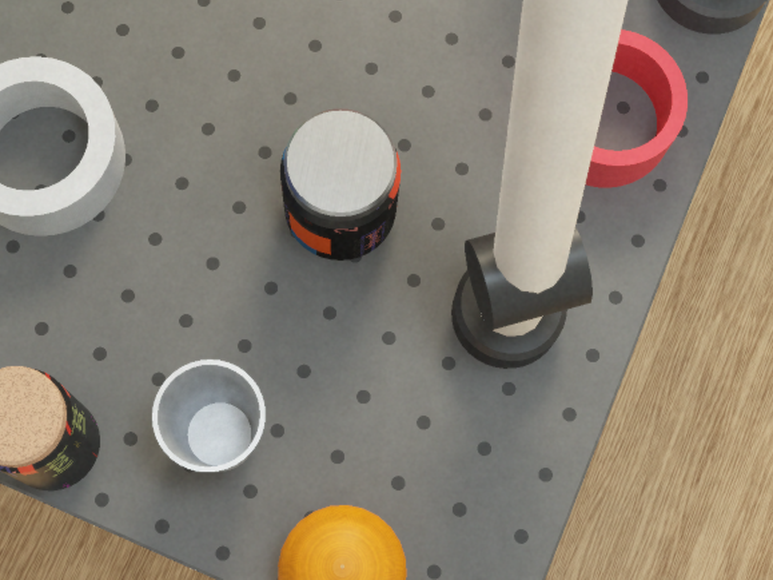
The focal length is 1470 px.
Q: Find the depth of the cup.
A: 96.5cm
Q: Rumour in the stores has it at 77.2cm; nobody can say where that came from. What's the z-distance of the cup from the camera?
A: 96.5cm
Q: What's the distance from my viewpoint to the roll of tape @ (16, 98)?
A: 99.7cm
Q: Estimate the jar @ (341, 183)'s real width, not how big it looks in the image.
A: 7.2cm
